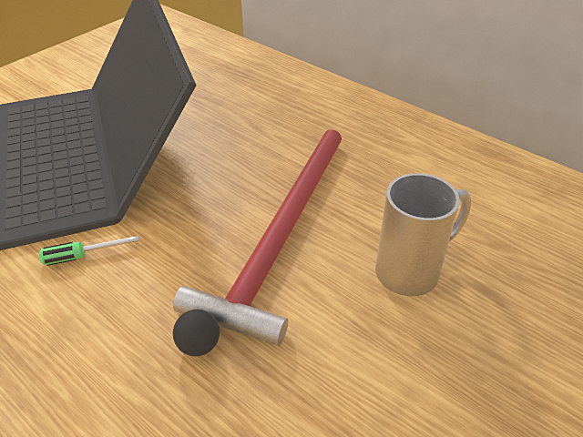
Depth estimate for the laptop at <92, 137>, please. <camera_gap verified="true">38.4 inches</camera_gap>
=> That's given as 38.4 inches.
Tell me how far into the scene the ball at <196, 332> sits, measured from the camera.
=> It's 25.1 inches away.
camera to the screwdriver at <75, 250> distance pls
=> It's 30.4 inches away.
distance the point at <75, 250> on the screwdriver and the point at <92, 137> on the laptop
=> I get 11 inches.
